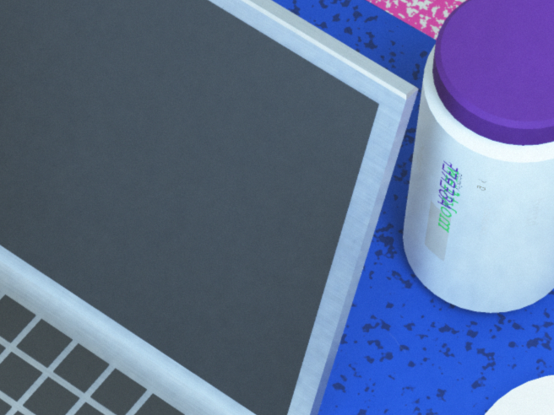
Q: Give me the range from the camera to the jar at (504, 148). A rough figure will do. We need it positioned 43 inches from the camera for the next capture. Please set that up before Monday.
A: 34 inches.
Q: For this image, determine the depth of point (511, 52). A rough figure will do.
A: 34 inches.
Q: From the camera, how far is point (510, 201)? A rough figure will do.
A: 35 inches.
